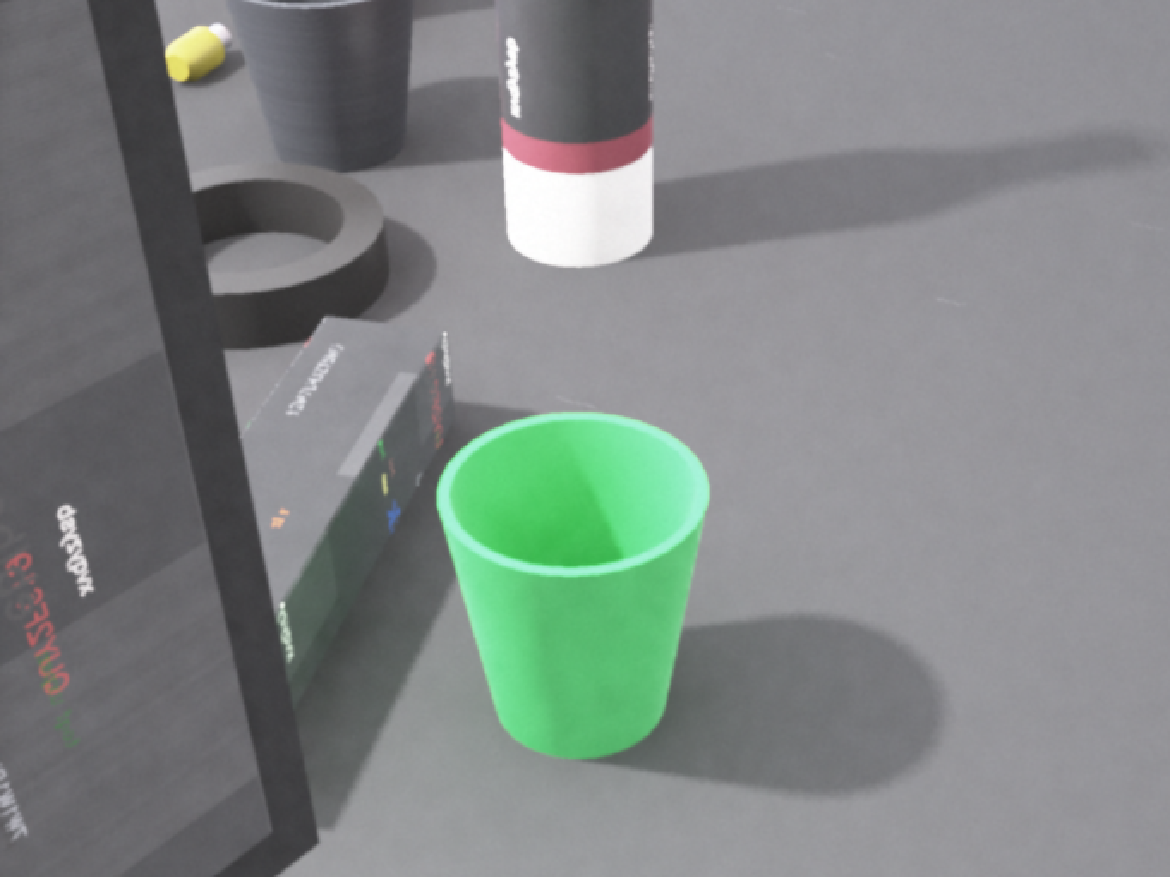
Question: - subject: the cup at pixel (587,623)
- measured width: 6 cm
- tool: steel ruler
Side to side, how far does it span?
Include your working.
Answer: Actual size = 6.0 cm (your figure)
No estimate is needed, so the answer is 6.0 cm.
